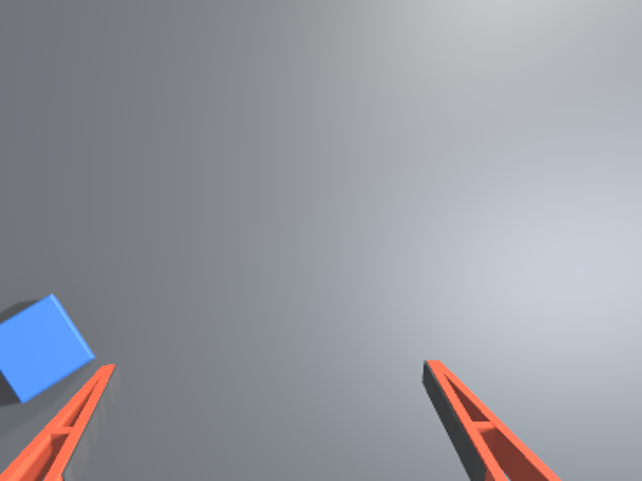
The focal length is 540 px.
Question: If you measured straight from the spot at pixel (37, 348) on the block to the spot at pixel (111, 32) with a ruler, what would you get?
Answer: 166 mm

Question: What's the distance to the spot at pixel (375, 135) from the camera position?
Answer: 318 mm

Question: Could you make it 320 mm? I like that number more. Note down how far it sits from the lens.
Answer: 318 mm

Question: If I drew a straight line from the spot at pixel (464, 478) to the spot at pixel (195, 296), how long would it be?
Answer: 175 mm

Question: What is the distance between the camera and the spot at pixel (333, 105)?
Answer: 313 mm

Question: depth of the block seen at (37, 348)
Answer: 220 mm

